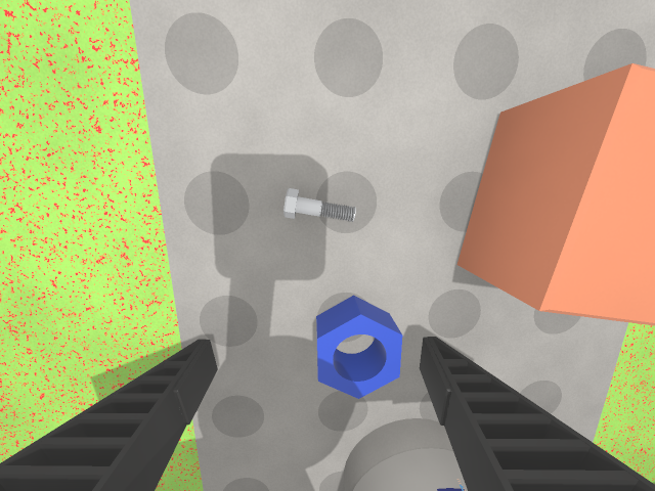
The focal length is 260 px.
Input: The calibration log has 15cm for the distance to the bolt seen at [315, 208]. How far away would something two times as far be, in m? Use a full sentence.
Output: That would be 0.3 meters.
